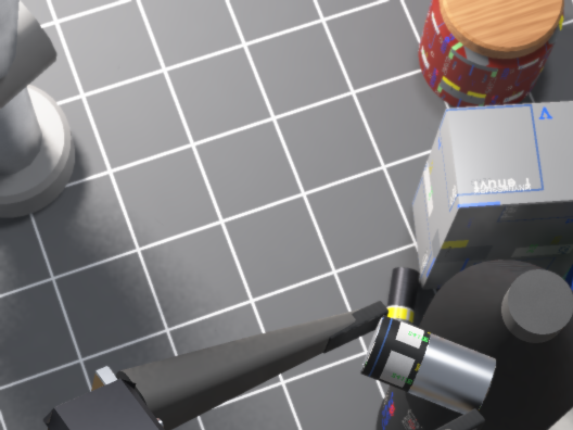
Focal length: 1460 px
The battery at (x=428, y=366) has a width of 2.6 cm.
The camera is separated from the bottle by 68.5 cm.
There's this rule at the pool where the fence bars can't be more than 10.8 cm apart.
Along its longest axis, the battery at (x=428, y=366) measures 5.1 cm.
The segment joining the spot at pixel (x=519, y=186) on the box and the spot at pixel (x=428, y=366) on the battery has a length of 25.9 cm.
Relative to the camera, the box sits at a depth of 82.6 cm.
